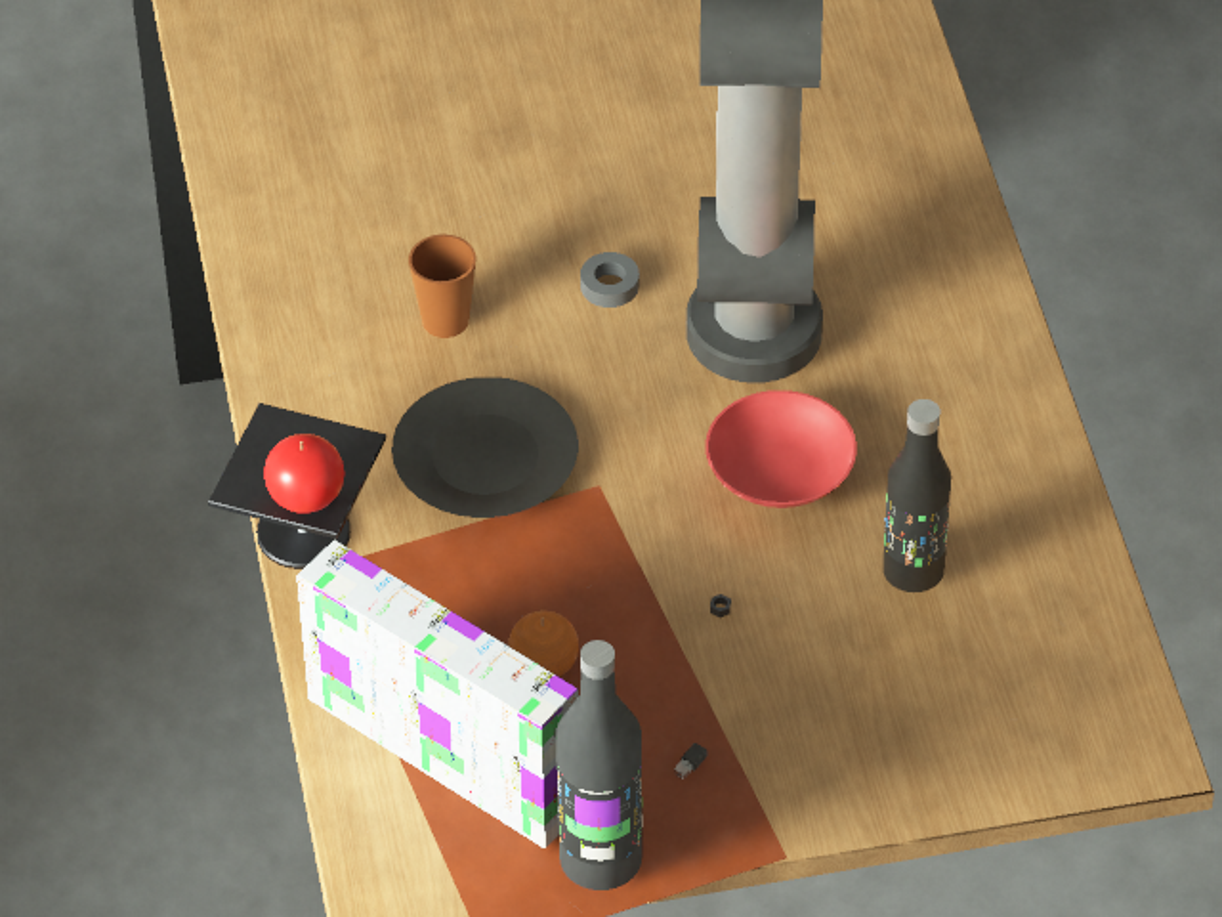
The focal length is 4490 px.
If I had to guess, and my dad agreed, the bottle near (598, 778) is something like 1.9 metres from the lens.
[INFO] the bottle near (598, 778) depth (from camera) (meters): 3.98
